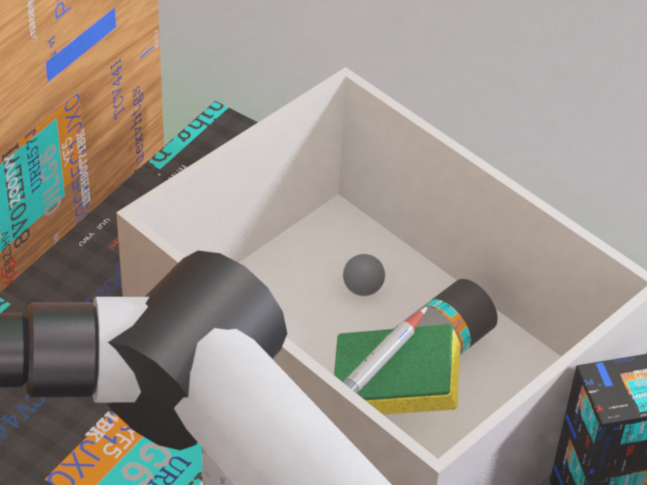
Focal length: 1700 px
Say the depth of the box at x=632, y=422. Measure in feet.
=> 4.7 ft.
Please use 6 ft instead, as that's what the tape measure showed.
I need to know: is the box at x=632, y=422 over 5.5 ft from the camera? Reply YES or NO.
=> YES.
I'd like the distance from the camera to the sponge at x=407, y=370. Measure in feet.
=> 6.5 ft.
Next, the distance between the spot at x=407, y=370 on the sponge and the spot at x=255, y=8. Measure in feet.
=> 7.6 ft.
